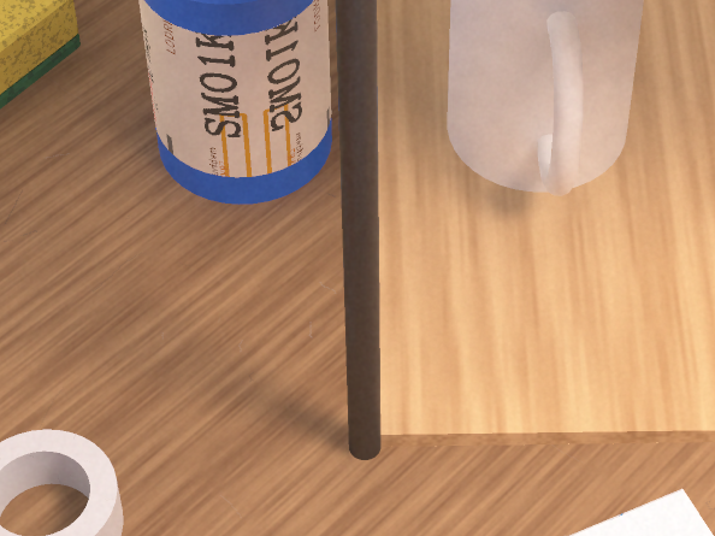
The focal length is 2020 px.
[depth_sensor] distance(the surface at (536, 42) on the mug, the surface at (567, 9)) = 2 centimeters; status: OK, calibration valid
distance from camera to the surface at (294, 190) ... 81 centimeters.
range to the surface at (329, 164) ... 82 centimeters.
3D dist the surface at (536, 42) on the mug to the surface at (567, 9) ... 2 centimeters.
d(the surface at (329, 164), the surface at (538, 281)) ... 11 centimeters.
